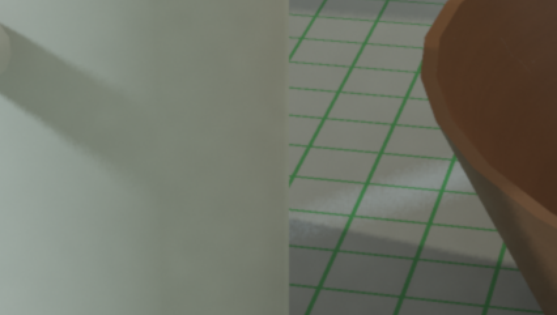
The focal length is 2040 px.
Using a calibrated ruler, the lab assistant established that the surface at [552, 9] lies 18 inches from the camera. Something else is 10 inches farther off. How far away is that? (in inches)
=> That comes to 28 inches.
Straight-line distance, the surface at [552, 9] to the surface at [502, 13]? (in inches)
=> I get 0.8 inches.
